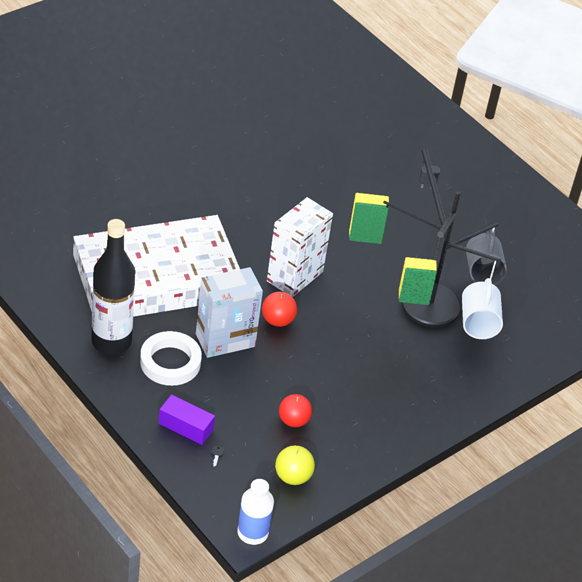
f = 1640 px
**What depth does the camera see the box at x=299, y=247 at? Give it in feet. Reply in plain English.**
10.2 ft.

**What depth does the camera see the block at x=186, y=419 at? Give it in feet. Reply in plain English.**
The depth is 9.6 ft.

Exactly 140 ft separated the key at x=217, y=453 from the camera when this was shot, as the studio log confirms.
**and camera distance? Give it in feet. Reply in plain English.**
140 ft can't be right. It looks like about 9.6 ft.

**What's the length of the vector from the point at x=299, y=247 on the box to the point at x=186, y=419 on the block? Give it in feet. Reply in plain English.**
About 1.4 ft apart.

